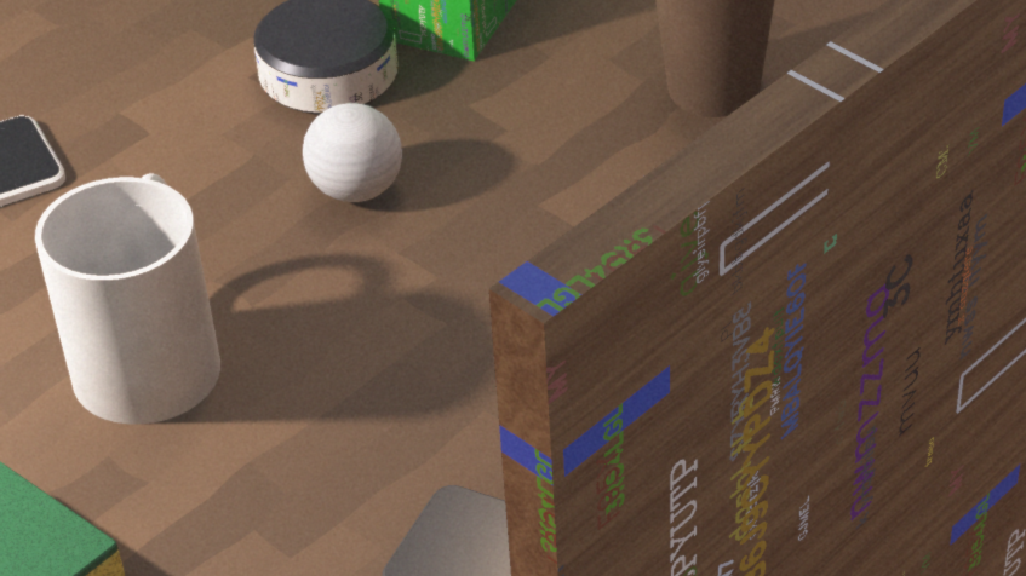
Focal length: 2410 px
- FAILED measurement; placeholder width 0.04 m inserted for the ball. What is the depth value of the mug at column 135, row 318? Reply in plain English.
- Maybe 1.23 m.
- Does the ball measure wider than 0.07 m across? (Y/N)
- N
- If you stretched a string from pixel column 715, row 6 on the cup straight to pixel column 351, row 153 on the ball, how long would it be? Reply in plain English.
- 0.23 m
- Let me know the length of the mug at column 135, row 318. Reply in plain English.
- Roughly 0.13 m at its longest.
